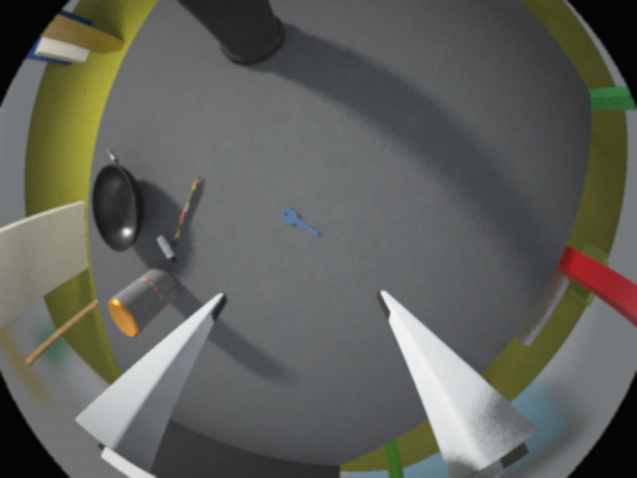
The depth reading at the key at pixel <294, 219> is 271 millimeters.
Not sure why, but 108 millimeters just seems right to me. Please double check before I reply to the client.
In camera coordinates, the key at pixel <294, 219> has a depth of 271 millimeters.
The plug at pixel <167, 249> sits 282 millimeters from the camera.
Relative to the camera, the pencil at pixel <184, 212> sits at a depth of 266 millimeters.
